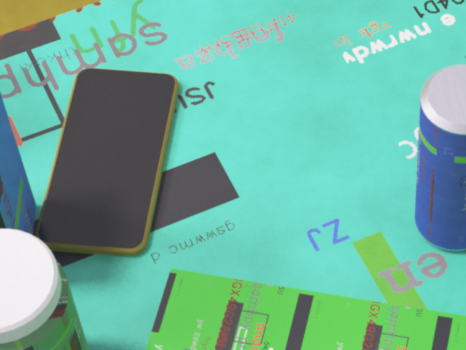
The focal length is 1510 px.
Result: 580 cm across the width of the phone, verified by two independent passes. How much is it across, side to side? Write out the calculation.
580 cm can't be right, so I'll go by the picture.
Distance: about 101.6 cm
Edges: (56, 151), (161, 172)
Span in pixels = sqrt((161 - 56)^2 + (172 - 151)^2) = 107 px
Actual span = distance * span in pixels / focal length = 101.6 * 107 / 1510 = 7.2 cm
